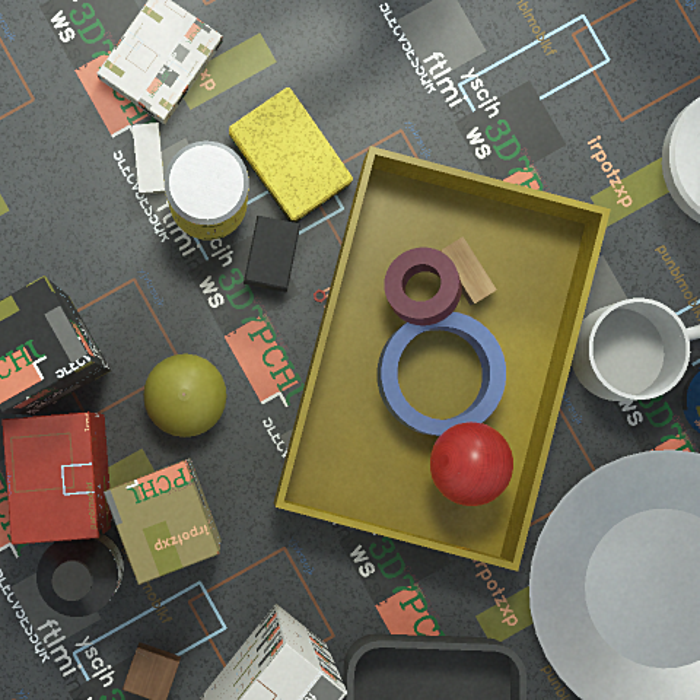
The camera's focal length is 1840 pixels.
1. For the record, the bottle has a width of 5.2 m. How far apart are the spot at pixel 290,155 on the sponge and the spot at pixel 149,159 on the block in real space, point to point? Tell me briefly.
roughly 0.12 m
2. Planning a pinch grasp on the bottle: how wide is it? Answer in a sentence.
Roughly 0.07 m. The 5.2 m figure must have the wrong number or unit.
